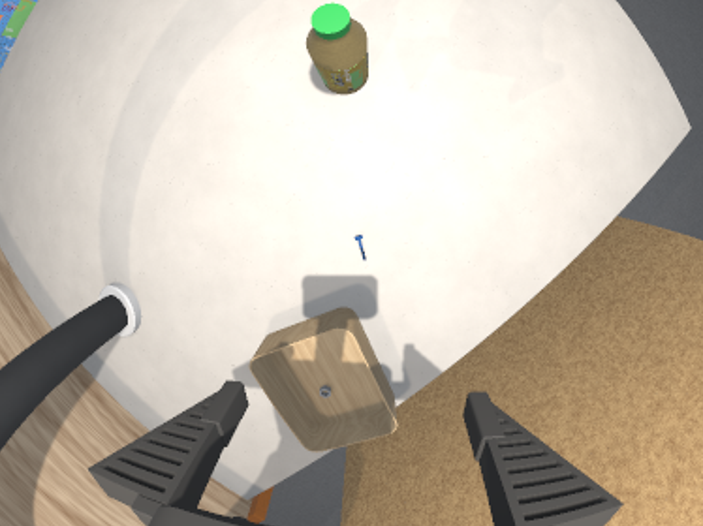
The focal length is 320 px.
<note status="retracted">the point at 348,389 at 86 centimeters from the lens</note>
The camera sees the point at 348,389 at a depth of 43.9 centimeters.
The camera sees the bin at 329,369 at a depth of 43.1 centimeters.
